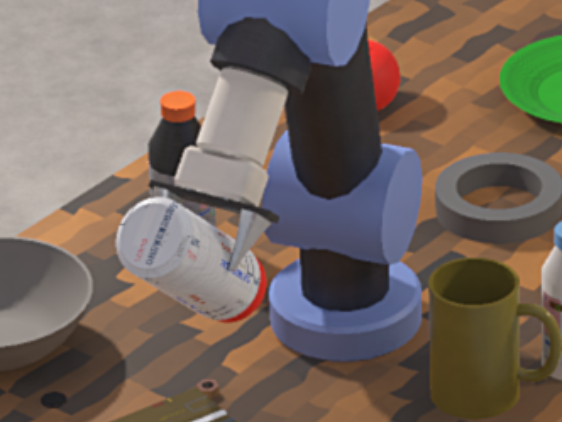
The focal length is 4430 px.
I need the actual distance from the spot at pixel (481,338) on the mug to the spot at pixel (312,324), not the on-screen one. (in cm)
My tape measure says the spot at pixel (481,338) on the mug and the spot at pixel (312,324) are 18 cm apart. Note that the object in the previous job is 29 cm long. 18 cm
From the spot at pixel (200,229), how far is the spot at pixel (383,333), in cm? 43 cm
